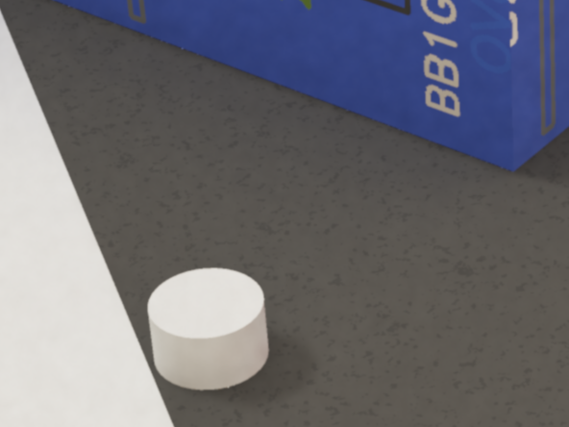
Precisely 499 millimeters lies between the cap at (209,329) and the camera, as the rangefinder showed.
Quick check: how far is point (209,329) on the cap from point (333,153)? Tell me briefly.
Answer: 84 millimeters
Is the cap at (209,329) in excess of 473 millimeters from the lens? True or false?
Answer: true
